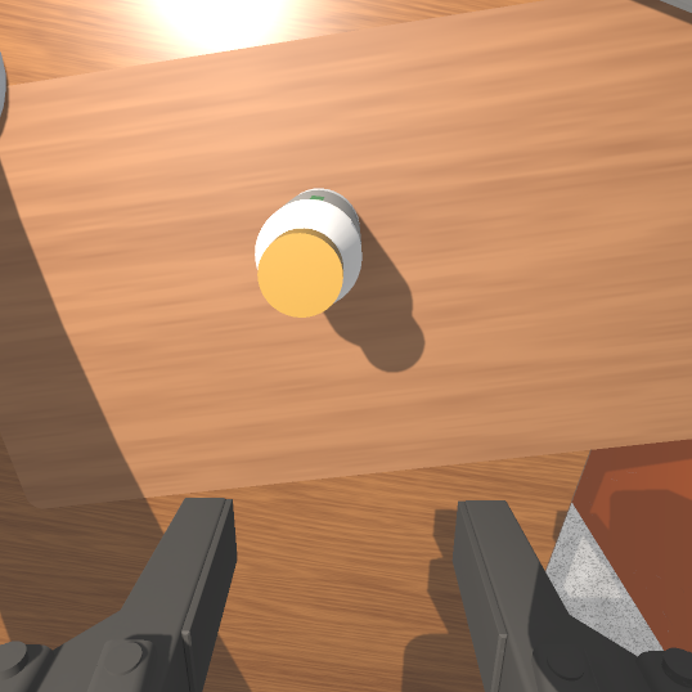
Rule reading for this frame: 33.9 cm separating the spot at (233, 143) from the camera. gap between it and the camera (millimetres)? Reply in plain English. Based on your figure, 339 millimetres.
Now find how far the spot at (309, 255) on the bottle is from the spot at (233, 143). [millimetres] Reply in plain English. 159 millimetres
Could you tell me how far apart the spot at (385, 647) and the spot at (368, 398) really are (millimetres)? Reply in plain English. Straight line: 245 millimetres.
